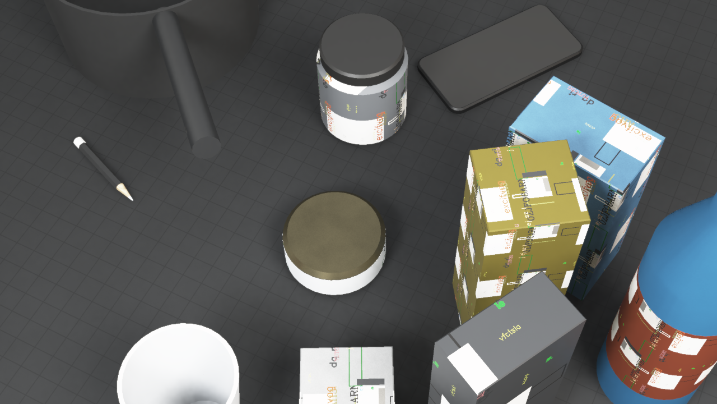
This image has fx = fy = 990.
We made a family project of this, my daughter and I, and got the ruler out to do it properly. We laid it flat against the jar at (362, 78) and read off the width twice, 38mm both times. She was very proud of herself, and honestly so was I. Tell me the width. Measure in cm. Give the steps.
True size = 3.8 cm (as stated)
No estimate is needed, so the answer is 3.8 cm.
